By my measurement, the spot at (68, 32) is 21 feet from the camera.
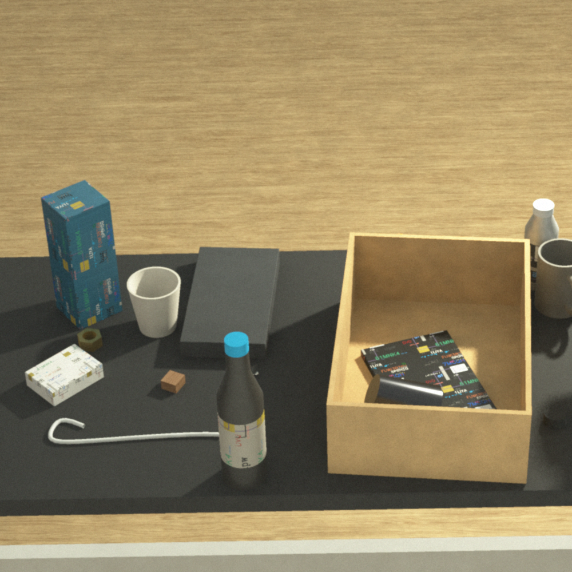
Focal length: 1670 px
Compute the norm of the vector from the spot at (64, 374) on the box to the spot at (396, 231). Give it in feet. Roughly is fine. roughly 7 feet
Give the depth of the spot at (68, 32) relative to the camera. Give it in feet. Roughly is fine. 21 feet
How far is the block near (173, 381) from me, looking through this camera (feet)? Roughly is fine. roughly 11 feet
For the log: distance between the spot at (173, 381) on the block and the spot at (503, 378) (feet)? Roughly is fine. roughly 2 feet
